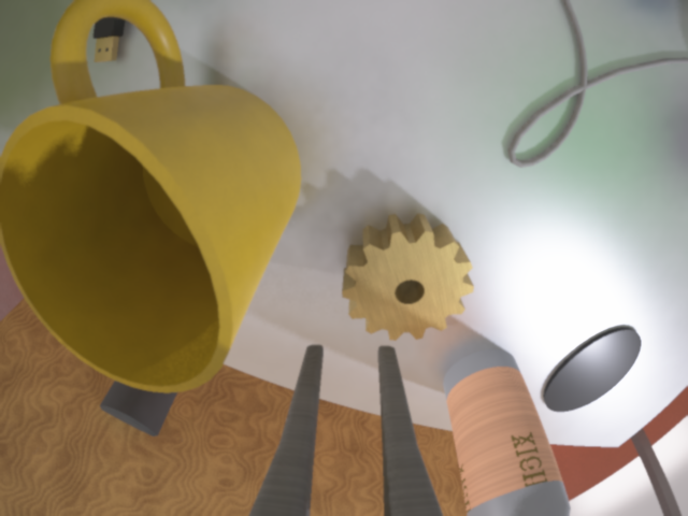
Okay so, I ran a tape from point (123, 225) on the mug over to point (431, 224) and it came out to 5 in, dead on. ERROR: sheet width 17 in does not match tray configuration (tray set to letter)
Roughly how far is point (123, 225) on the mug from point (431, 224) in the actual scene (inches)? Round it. 5 in
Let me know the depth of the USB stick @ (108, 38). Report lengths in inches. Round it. 3 in
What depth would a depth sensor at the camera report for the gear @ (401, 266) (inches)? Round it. 5 in
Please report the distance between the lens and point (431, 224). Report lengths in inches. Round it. 5 in
